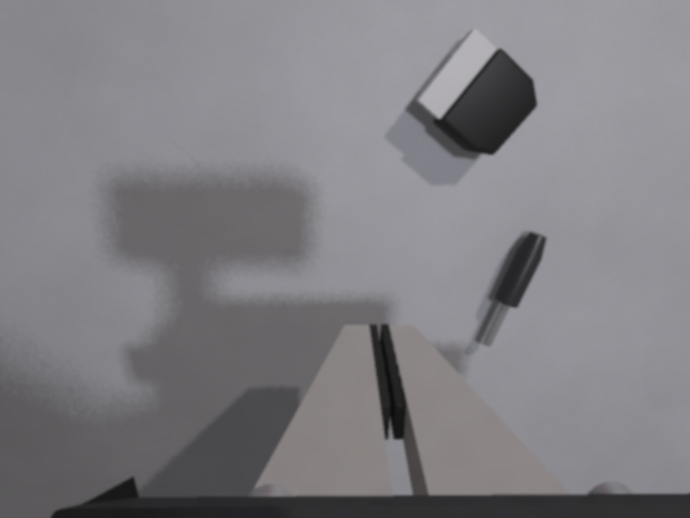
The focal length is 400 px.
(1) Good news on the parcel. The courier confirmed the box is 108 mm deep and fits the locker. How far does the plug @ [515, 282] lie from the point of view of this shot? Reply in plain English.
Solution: Approximately 133 mm.
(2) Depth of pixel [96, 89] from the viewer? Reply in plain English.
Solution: 119 mm.
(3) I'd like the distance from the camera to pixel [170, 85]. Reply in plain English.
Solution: Depth: 118 mm.
